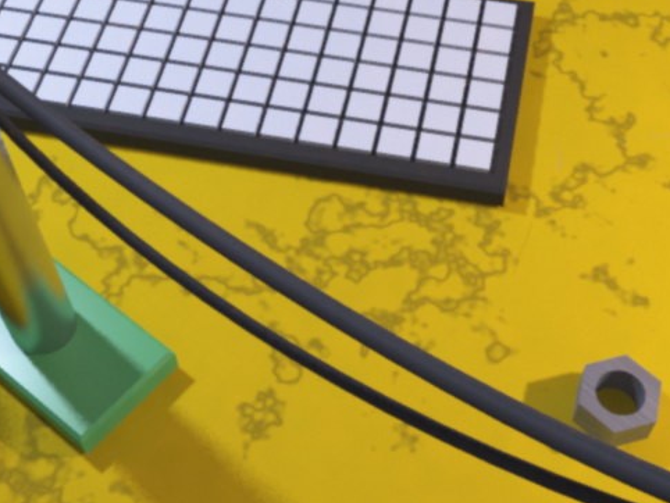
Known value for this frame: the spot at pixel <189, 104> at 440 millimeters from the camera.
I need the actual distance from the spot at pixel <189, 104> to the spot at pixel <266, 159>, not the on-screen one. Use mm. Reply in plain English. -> A straight line from the spot at pixel <189, 104> to the spot at pixel <266, 159> would be 40 millimeters long.
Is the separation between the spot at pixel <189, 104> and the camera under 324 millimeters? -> No.
